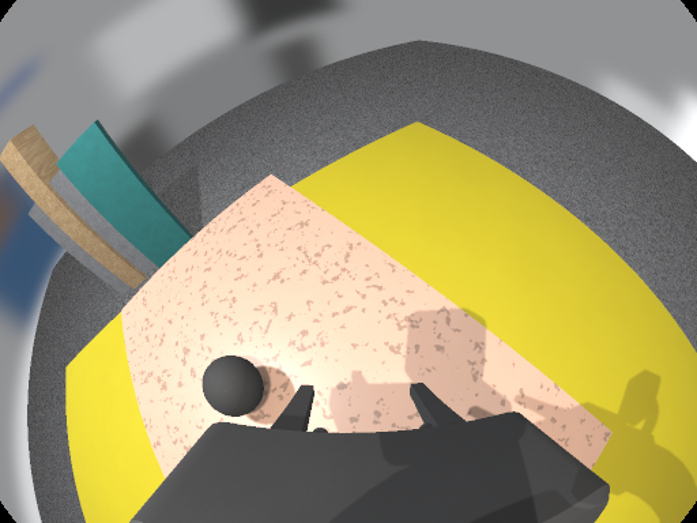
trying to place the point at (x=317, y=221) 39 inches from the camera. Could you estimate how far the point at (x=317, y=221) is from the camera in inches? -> 15
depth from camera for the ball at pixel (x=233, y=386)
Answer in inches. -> 8
